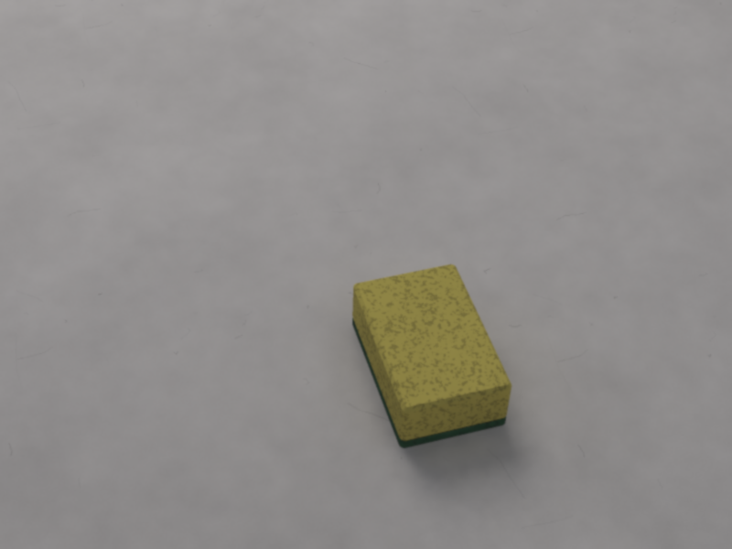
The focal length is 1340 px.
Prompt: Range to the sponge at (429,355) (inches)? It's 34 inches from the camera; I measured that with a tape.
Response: 34 inches.

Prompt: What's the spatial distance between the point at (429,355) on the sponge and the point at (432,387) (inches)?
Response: 1 inch.

